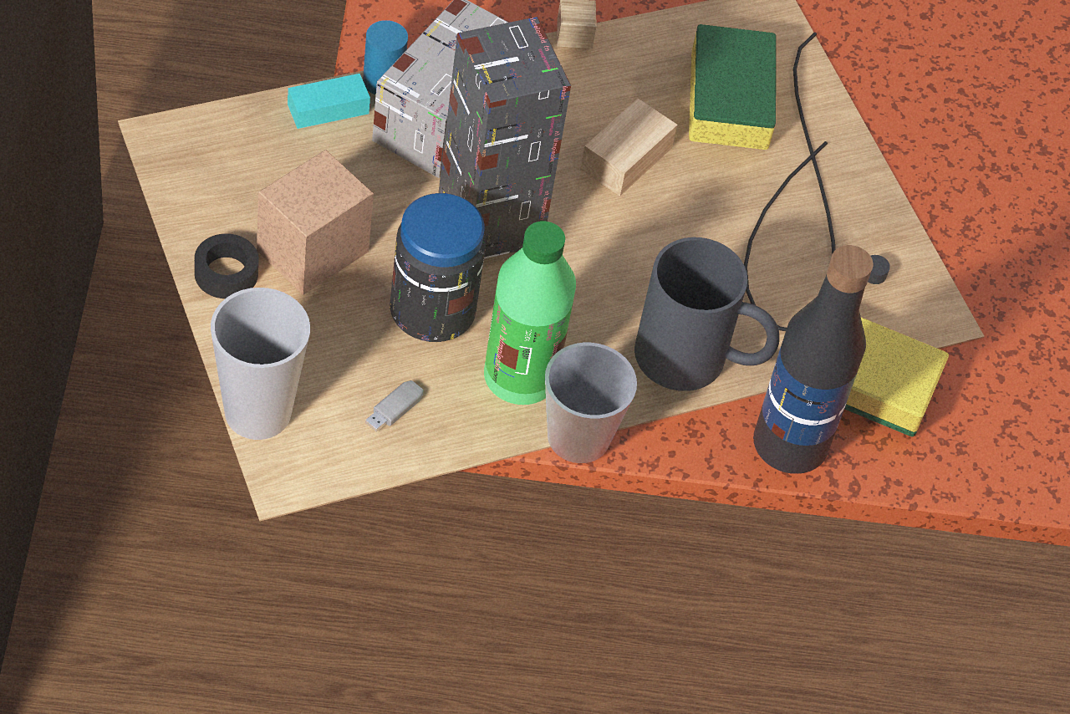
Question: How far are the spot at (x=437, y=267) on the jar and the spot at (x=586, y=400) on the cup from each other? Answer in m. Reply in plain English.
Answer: It's about 0.16 m.

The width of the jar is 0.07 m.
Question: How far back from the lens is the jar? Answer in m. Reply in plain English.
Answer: The camera is 1.98 m from the jar.

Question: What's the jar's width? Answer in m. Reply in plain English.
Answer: According to the information above, 0.07 m.

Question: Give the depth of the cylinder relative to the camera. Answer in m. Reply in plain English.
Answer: 2.16 m.

